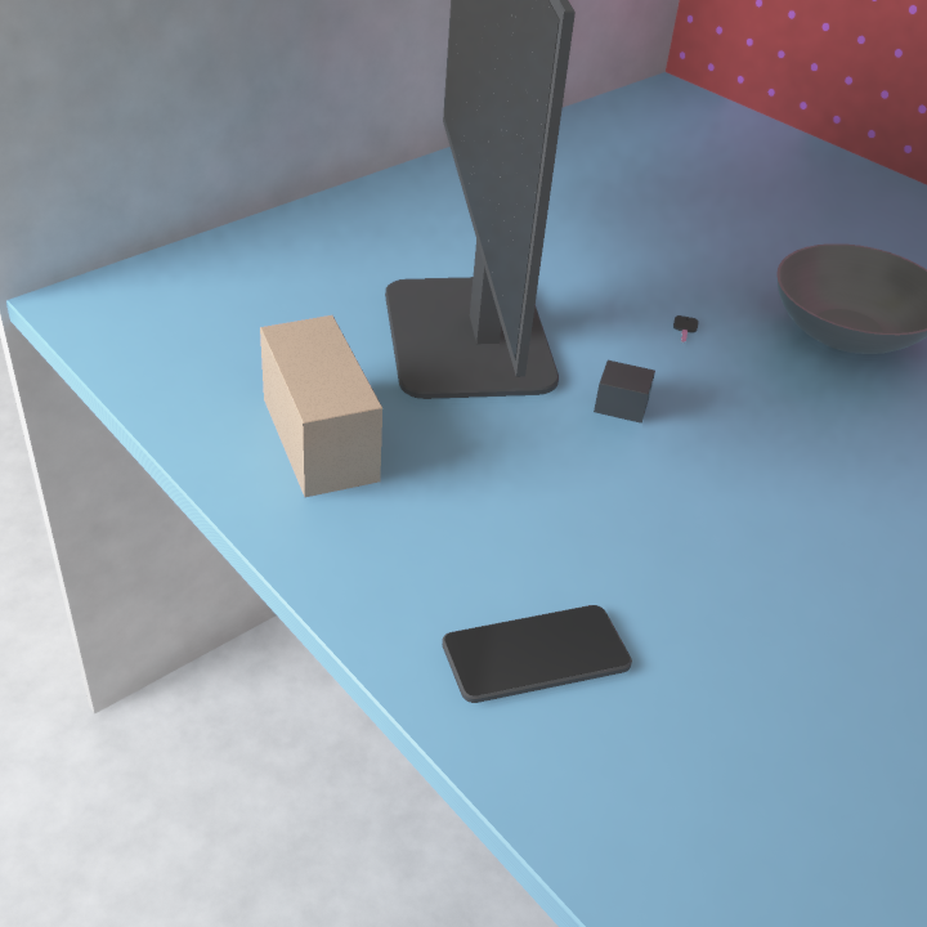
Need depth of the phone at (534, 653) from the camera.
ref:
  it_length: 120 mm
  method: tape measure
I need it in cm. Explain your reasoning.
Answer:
Actual span ≈ 12.0 cm (from the question)
Edges: (452, 669), (618, 635)
Span in pixels = √((618 - 452)² + (669 - 635)²) = 169 px
Focal length ≈ 1130 px
Depth = focal length × actual span / span in pixels = 1130 × 12.0 / 169 = 80.2 cm
